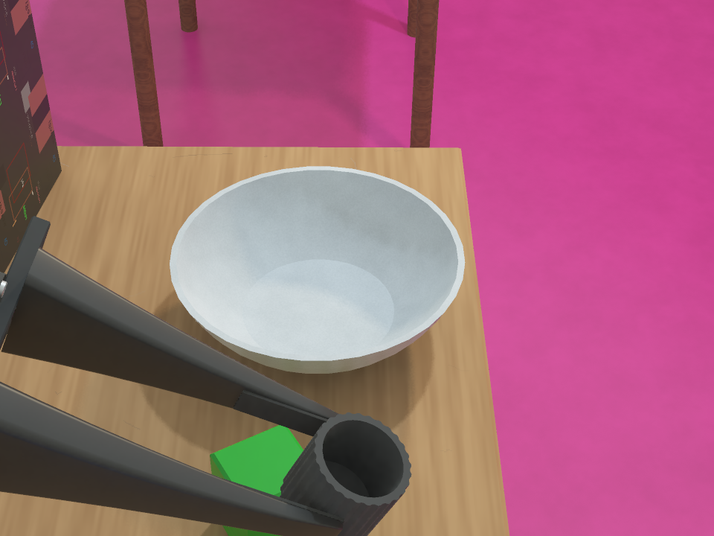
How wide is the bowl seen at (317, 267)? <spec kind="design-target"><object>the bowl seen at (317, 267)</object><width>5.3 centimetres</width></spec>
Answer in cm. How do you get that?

Distance from the camera ≈ 52.7 cm
Edges: (170, 270), (463, 270)
Size in the image = 463 − 170 = 293 px
Focal length ≈ 1190 px
Actual size = distance from the camera × size in the image / focal length = 52.7 × 293 / 1190 = 13.0 cm
